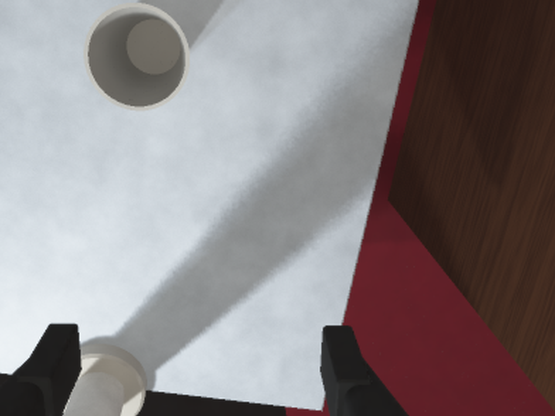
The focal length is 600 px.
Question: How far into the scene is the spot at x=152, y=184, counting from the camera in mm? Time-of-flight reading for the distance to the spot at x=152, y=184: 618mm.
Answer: 618

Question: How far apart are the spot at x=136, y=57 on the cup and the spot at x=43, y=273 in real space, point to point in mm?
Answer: 261

